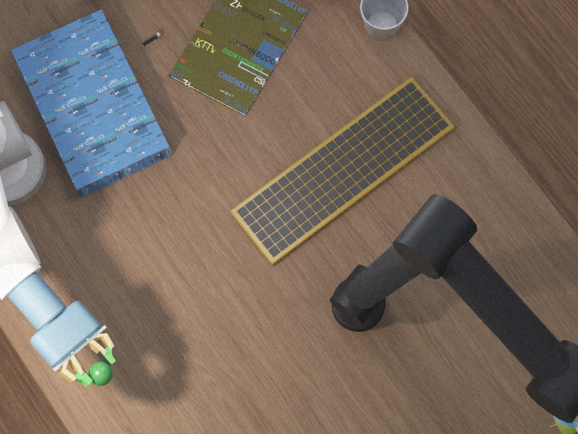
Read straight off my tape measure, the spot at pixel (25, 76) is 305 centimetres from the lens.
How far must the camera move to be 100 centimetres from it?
205 centimetres
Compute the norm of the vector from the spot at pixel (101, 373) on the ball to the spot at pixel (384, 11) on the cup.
119 centimetres
